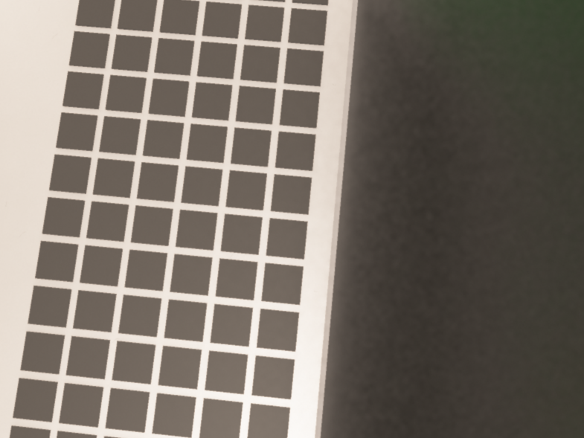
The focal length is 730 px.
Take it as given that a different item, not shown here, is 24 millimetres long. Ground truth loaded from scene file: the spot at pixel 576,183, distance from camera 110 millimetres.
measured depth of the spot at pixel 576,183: 110 millimetres.
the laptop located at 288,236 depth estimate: 224 millimetres.
